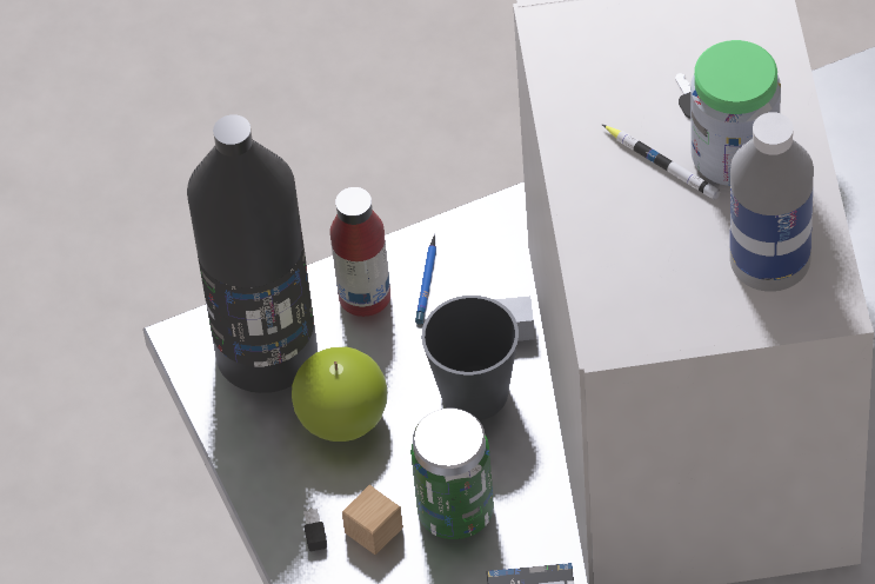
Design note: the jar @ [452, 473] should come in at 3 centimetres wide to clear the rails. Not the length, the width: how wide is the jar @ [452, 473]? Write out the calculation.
Distance from the camera ~ 325.3 cm
Endpoints: (413, 477), (491, 469)
Size in pixels = sqrt((491 - 413)**2 + (477 - 469)**2) = 78 px
Focal length ~ 3980 px
Physical size = distance from the camera * size in pixels / focal length = 325.3 * 78 / 3980 = 6.4 cm
